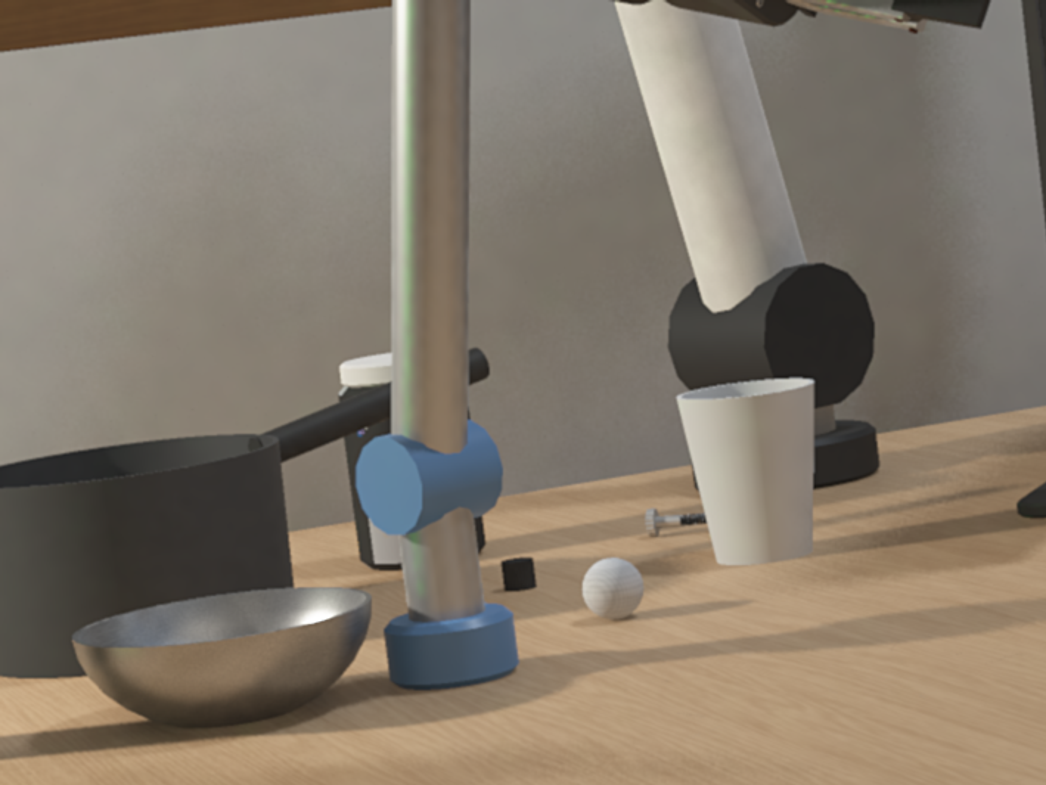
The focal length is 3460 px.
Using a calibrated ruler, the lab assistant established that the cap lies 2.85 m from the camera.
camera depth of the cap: 2.85 m
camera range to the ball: 2.63 m
